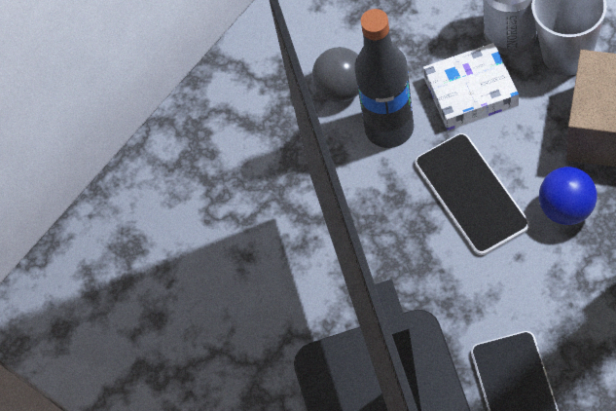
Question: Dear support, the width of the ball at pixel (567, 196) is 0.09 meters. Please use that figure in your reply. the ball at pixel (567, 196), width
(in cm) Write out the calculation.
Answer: Actual span ≈ 9.0 cm, as given
No estimate is needed, so the answer is 9.0 cm.
